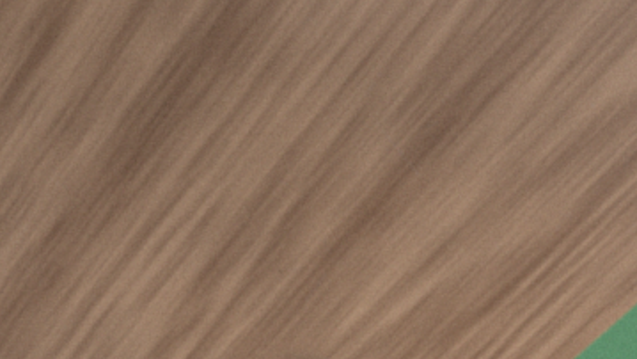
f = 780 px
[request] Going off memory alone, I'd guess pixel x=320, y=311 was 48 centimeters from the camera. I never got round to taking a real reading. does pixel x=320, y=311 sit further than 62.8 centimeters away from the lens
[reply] No.
